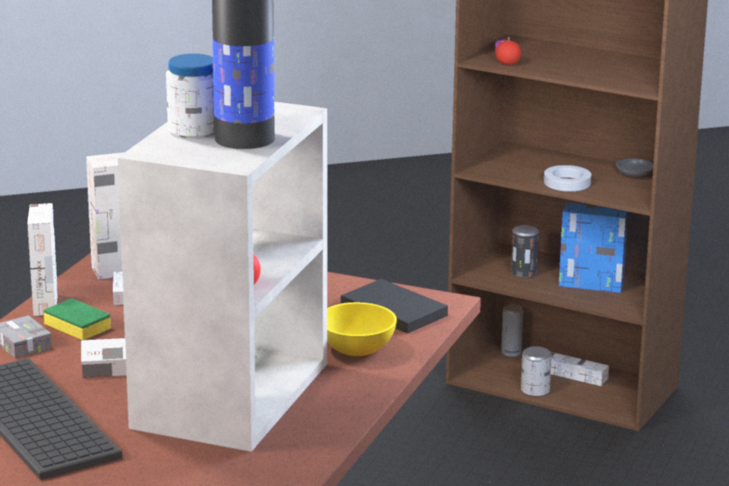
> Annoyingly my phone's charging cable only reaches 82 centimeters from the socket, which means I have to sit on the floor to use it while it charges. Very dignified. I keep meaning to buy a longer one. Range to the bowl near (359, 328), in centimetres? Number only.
329
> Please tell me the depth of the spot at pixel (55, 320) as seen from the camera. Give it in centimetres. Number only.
331
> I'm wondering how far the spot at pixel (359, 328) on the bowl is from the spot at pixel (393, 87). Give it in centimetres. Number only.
336
